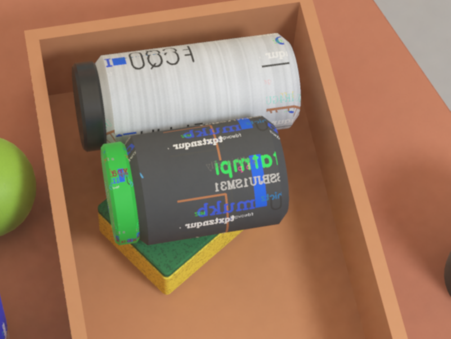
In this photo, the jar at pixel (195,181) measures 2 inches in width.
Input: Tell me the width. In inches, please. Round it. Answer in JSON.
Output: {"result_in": 2}
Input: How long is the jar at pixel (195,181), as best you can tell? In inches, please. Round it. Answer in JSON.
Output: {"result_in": 3}
